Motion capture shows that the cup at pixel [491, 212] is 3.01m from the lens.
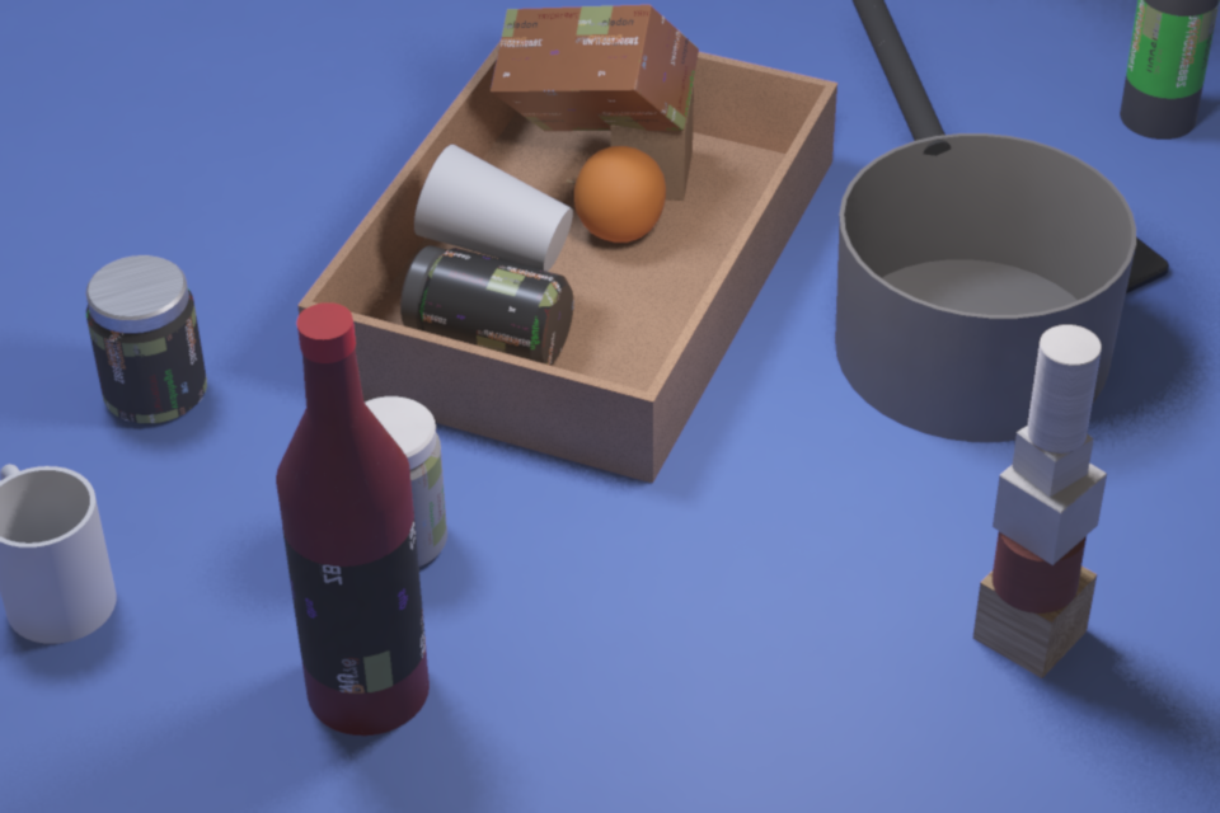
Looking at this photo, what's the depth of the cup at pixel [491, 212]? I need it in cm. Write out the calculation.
Distance from the camera ≈ 301.0 cm, as given
So the depth is 301.0 cm.
